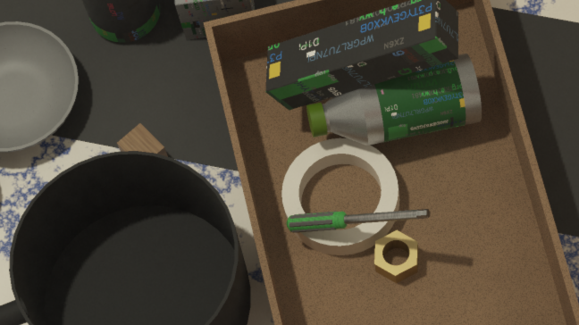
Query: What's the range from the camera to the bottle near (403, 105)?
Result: Around 178 cm.
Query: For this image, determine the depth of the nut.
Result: The camera is 180 cm from the nut.
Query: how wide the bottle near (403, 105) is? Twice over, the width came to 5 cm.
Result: The stated value is 5 cm.
